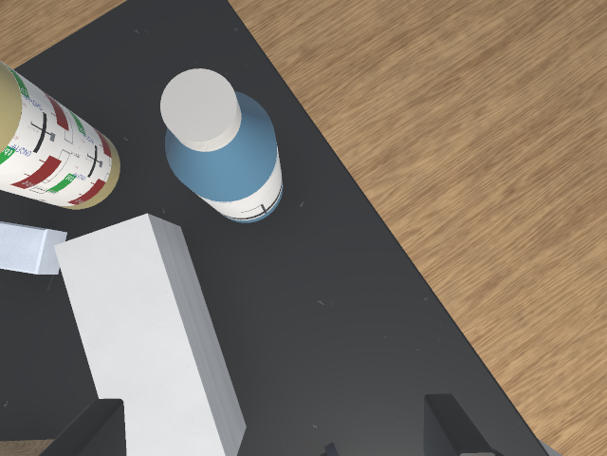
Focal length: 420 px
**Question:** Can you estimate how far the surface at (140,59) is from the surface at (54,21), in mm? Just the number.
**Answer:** 912

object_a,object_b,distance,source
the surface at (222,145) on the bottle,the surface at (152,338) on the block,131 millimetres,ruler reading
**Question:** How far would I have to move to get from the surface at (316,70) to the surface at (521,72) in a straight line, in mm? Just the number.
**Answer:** 520

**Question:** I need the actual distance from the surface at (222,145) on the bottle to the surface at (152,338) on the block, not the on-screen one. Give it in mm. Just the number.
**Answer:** 131

